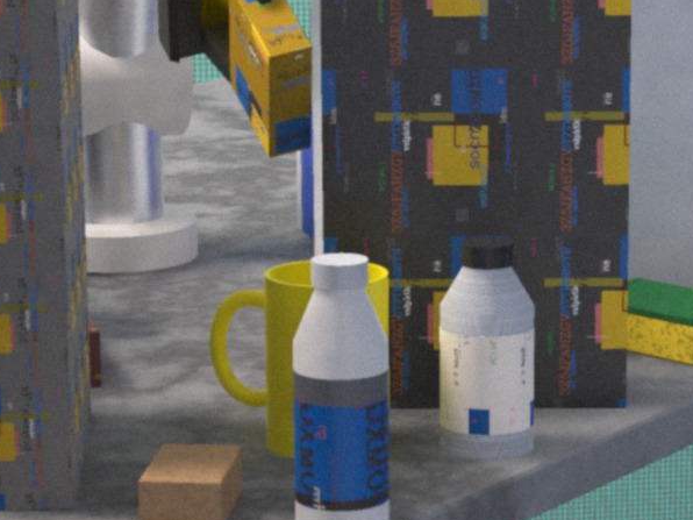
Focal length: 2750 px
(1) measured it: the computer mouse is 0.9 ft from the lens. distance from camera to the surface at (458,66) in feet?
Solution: About 5.4 ft.
